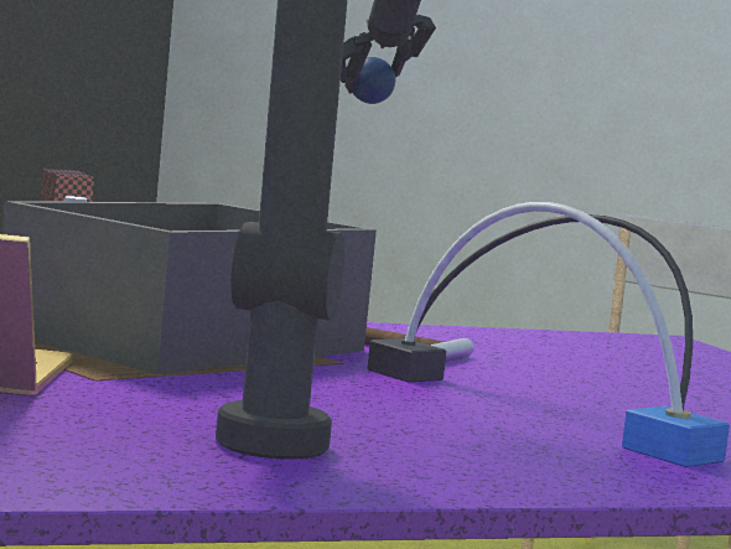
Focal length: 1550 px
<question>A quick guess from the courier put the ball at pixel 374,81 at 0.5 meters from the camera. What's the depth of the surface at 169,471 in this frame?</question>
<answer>About 1.4 meters from the camera.</answer>
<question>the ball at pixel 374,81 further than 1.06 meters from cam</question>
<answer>yes</answer>
